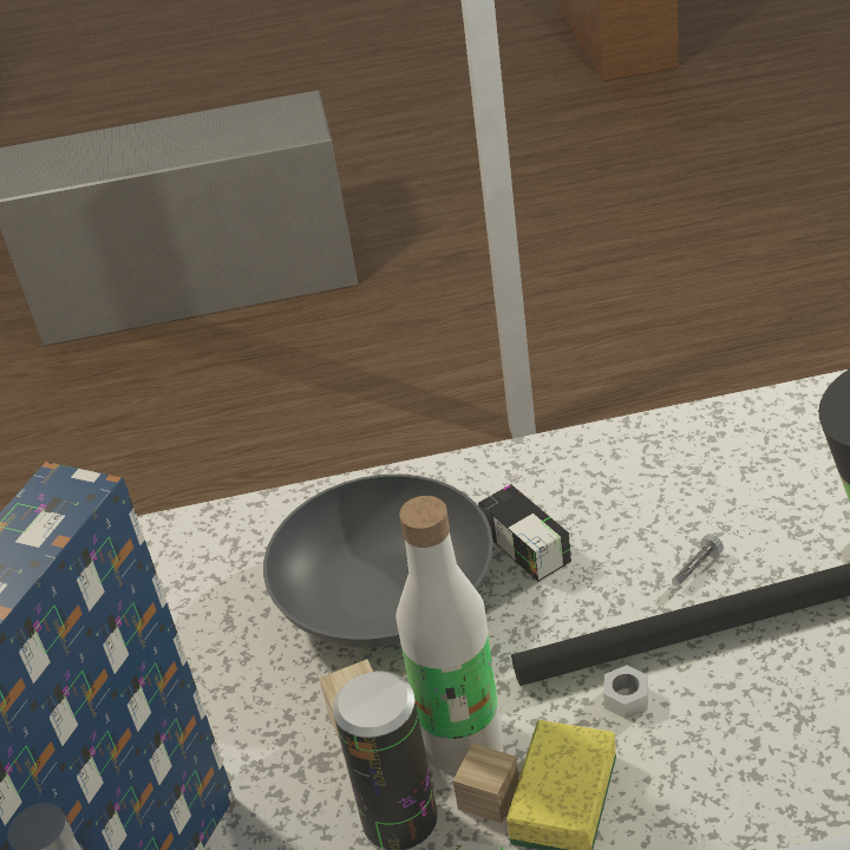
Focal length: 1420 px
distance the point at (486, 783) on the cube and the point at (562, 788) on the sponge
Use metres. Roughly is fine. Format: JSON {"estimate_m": 0.05}
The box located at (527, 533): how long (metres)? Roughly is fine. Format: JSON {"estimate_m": 0.09}
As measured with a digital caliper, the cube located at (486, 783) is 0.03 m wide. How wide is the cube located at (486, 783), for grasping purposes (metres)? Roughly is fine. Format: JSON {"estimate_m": 0.03}
